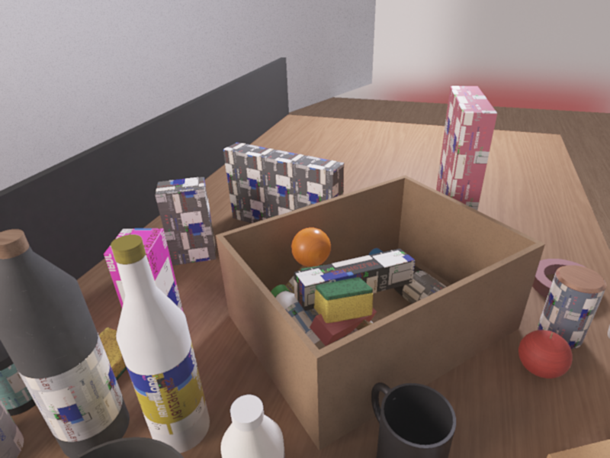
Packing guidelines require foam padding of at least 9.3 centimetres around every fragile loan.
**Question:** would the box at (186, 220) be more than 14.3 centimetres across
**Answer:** no

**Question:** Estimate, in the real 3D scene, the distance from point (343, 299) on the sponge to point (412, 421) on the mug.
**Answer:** roughly 17.4 centimetres

